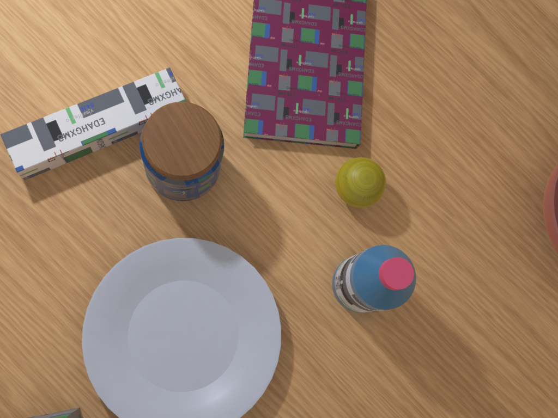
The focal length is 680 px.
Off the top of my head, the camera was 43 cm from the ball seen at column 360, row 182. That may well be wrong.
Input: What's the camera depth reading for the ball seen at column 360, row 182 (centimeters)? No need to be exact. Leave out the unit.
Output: 74
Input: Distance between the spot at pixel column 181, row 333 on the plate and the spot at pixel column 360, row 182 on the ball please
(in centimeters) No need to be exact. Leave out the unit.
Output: 25
